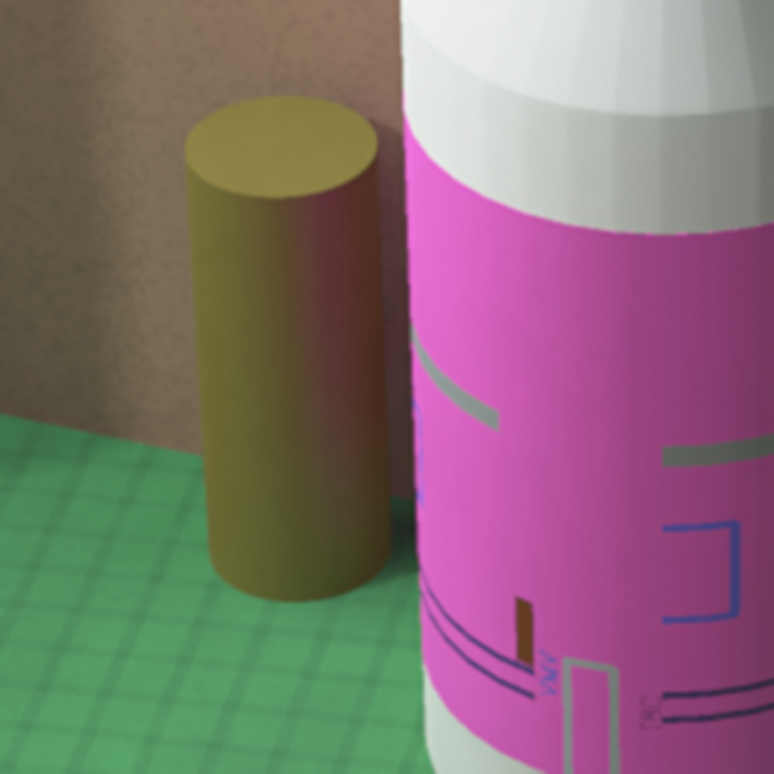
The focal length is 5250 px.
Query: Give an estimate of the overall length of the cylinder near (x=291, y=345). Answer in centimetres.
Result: 7.5 centimetres.
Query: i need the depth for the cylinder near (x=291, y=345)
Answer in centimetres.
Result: 74.5 centimetres.
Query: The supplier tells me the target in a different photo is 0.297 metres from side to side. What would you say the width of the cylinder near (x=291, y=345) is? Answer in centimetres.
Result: 2.7 centimetres.
